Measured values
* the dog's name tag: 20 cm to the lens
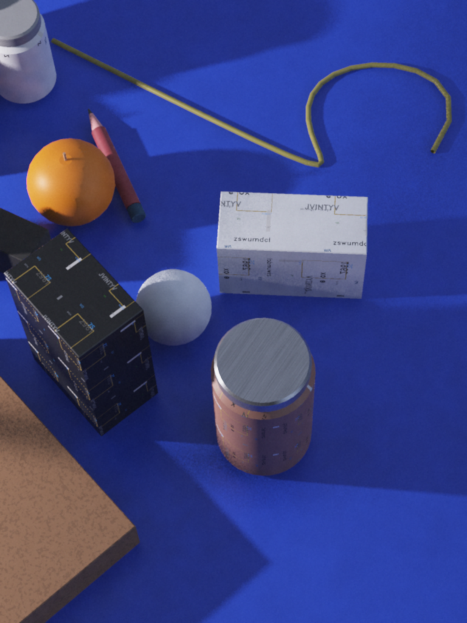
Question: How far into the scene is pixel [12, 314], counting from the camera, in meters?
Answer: 1.234 metres

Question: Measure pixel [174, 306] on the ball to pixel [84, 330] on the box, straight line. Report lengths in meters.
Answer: 0.132 metres

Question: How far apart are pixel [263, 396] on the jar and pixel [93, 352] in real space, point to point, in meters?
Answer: 0.135 metres

